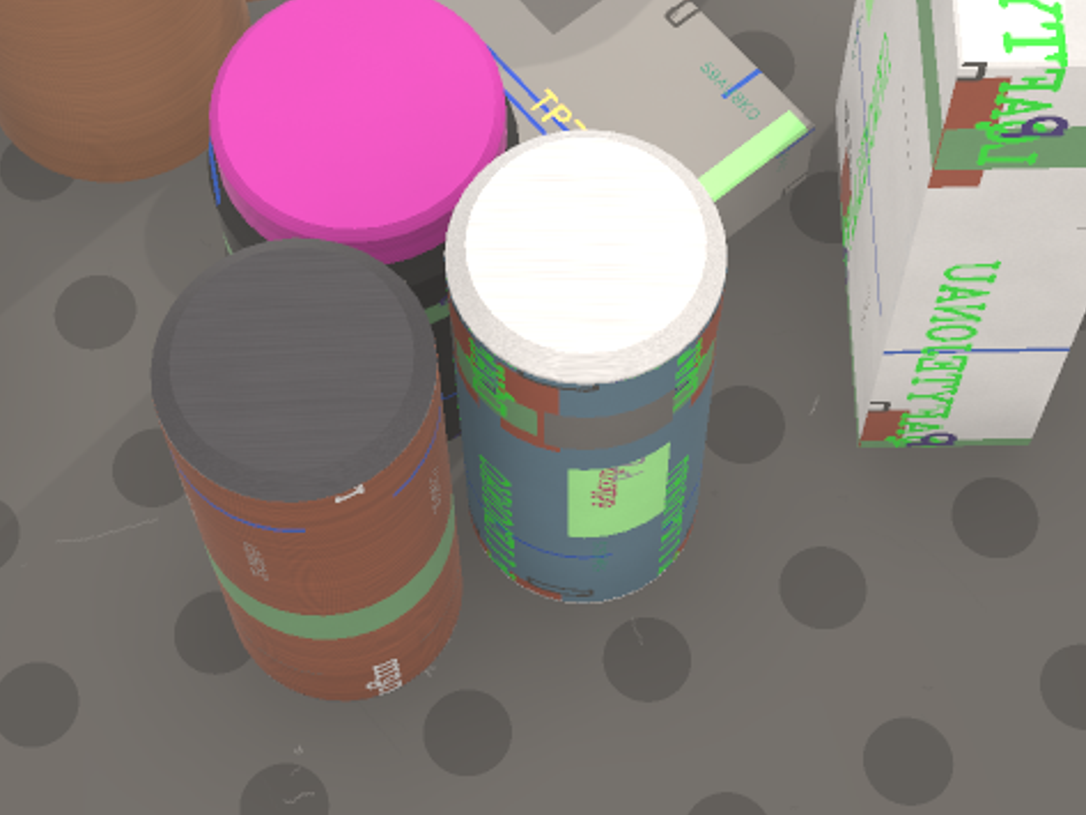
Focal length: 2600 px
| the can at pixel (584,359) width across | 4.9 cm |
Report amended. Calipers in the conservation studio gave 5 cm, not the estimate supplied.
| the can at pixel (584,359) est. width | 5 cm |
